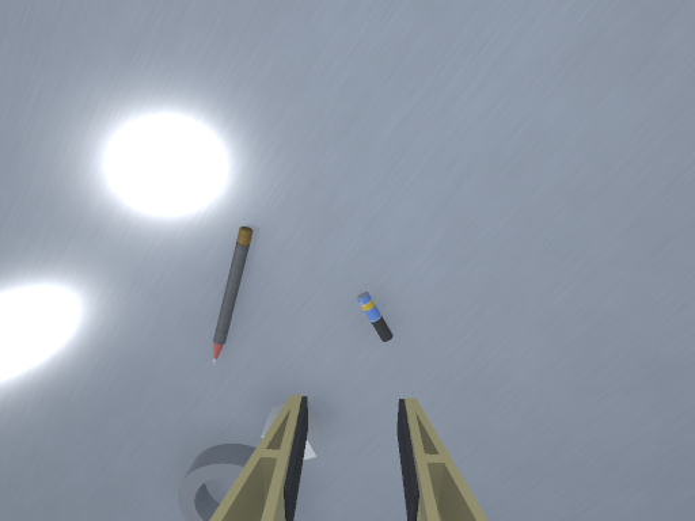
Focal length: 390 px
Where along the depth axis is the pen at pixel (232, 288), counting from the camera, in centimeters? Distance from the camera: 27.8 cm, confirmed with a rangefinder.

27.8

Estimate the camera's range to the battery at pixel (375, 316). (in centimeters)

27.7

